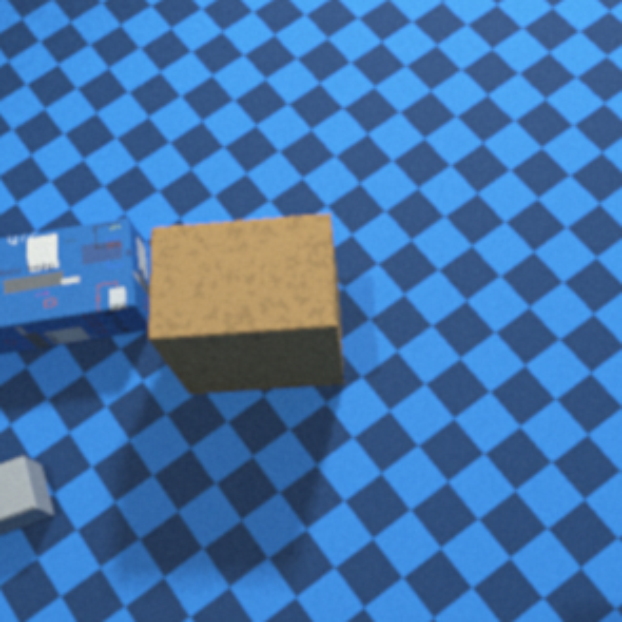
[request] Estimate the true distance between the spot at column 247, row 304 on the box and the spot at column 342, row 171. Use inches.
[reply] About 6 in apart.
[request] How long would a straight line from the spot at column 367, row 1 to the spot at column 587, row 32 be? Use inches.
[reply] approx 5.5 in
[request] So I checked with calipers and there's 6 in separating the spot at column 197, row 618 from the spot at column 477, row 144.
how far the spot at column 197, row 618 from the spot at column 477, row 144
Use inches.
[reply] 6 in
